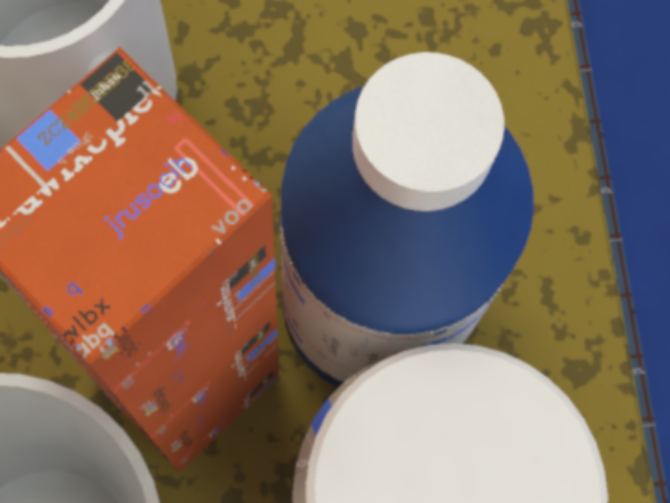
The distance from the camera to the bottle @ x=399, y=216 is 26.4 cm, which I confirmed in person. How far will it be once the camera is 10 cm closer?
16.4 cm.

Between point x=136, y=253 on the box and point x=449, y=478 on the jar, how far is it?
Approximately 11 cm.

